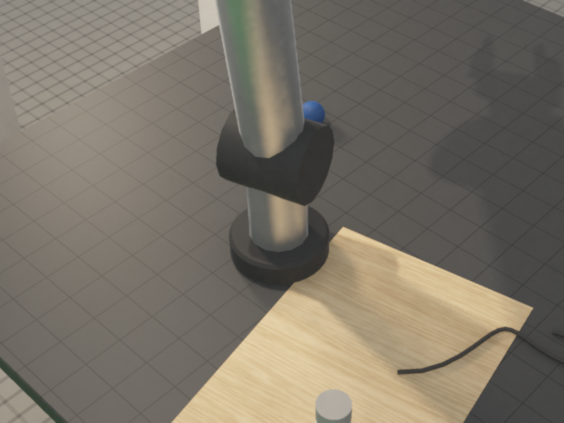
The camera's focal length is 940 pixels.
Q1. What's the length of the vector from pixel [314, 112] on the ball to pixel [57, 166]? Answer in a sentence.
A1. The vector from pixel [314, 112] on the ball to pixel [57, 166] has a length of 0.38 m.

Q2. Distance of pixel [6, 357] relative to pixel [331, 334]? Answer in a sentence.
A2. From pixel [331, 334] to pixel [6, 357] it is 0.382 m.

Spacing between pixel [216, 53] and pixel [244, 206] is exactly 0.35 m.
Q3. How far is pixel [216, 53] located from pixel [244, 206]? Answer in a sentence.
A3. A string stretched from pixel [216, 53] to pixel [244, 206] would measure 0.35 m.

